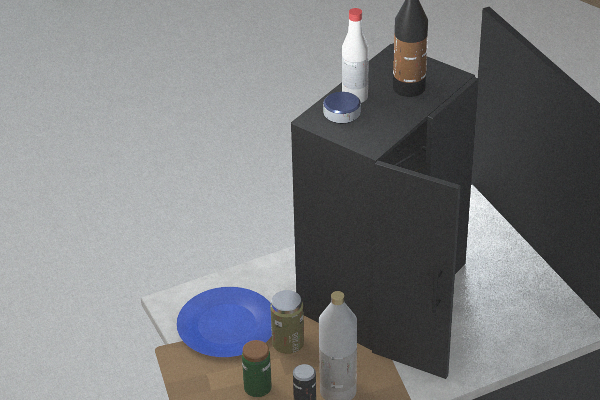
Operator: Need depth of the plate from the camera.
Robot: The camera is 11.8 ft from the plate.
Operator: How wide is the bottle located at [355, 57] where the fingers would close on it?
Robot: Close to 0.2 ft.
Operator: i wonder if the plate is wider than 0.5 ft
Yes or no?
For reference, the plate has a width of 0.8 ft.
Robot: Yes
